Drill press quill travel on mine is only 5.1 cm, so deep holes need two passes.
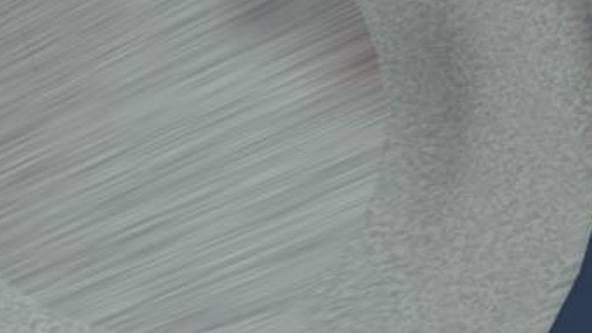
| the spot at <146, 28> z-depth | 21.7 cm |
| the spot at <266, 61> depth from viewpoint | 21.7 cm |
